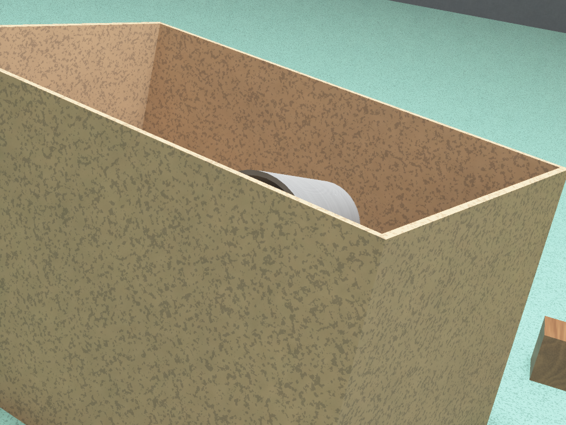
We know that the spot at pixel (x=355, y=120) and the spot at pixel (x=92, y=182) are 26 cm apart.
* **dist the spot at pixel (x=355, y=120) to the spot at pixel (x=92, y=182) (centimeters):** 26
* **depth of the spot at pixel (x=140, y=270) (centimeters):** 59
